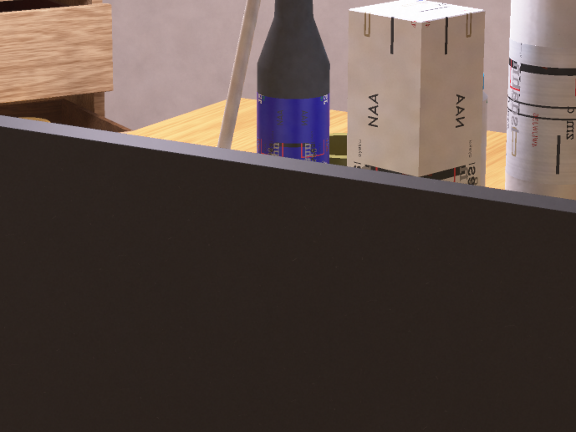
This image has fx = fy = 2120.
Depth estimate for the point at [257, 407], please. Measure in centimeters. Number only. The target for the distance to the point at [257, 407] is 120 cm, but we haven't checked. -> 103.9
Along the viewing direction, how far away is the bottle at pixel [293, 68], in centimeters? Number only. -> 171.1
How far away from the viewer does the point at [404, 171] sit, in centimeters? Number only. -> 159
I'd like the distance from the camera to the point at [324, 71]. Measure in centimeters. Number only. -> 172.6
